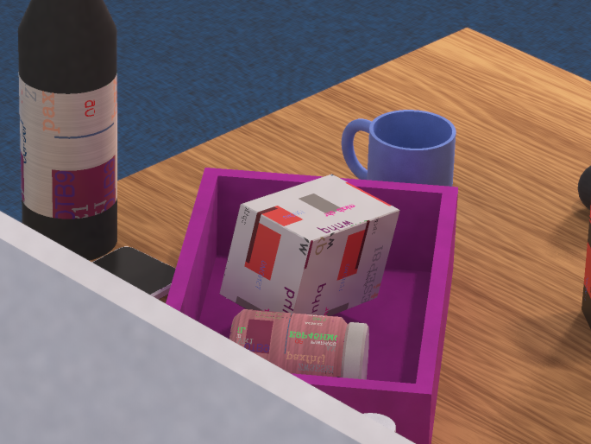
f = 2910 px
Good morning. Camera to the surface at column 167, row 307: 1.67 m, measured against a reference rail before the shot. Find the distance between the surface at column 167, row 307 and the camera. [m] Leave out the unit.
1.67
